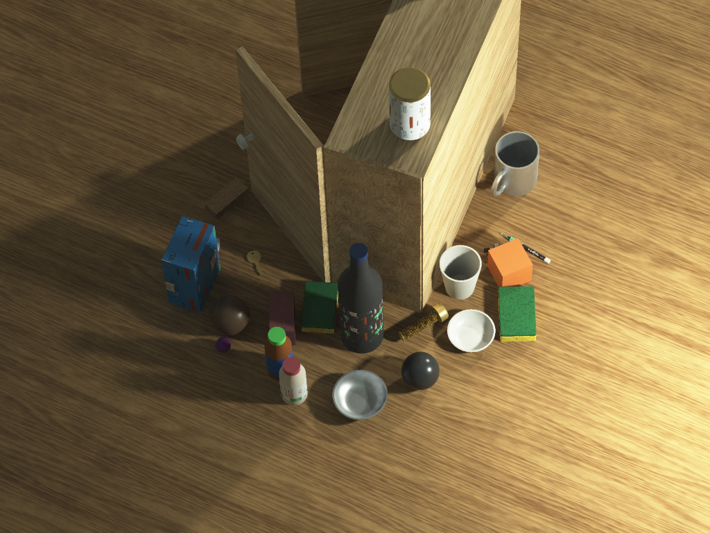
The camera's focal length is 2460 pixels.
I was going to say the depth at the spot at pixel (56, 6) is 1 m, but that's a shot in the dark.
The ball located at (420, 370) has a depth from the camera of 4.2 m.
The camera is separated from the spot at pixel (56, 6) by 4.7 m.
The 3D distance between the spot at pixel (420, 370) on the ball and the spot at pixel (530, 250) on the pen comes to 0.3 m.
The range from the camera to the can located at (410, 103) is 3.9 m.
